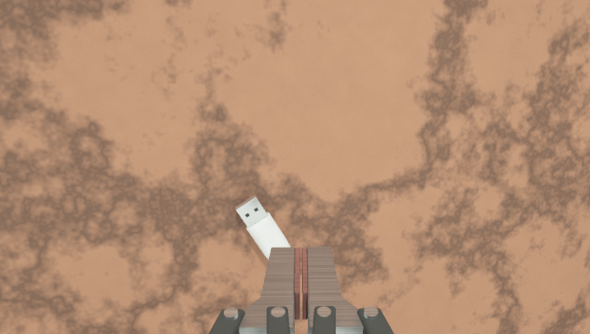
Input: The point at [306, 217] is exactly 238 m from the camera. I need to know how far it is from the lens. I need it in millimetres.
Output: It looks closer to 238 millimetres, so I'd double-check that 238 m.
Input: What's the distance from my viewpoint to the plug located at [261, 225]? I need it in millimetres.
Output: 223 millimetres
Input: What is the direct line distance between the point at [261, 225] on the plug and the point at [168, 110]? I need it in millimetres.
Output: 73 millimetres
